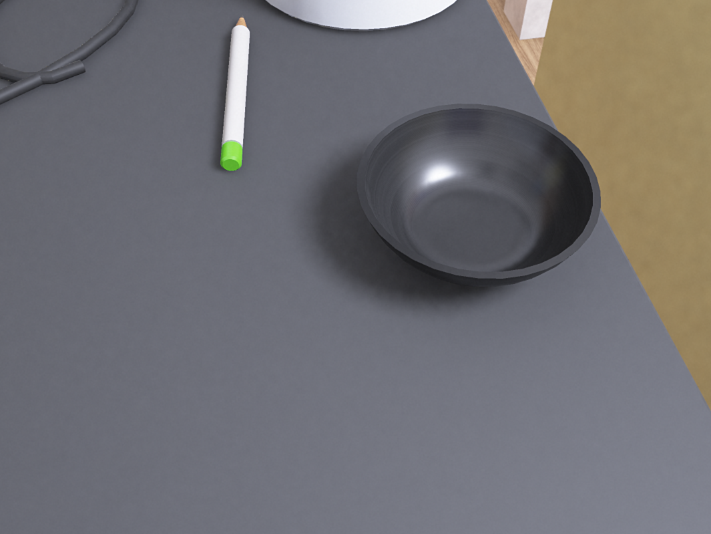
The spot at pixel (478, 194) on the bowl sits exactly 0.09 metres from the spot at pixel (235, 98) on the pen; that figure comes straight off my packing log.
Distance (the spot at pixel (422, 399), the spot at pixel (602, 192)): 0.47 metres
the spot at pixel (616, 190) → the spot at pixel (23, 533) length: 0.52 metres
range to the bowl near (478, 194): 0.26 metres
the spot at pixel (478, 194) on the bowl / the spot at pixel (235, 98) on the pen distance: 0.09 metres
